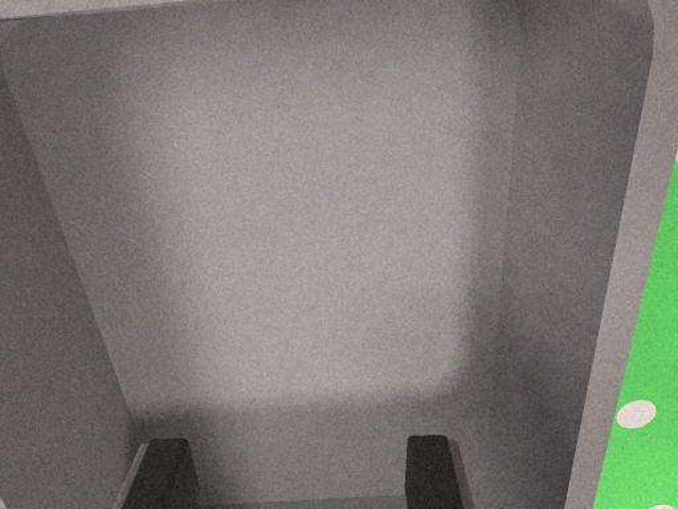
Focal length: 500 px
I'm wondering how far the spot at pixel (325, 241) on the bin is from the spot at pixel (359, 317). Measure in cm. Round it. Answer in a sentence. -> A string stretched from the spot at pixel (325, 241) on the bin to the spot at pixel (359, 317) would measure 3 cm.
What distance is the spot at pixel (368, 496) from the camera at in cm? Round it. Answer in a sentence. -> The spot at pixel (368, 496) sits 21 cm from the camera.
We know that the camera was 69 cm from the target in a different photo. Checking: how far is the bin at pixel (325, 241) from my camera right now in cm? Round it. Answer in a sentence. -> The z-distance from the camera to the bin at pixel (325, 241) is 16 cm.
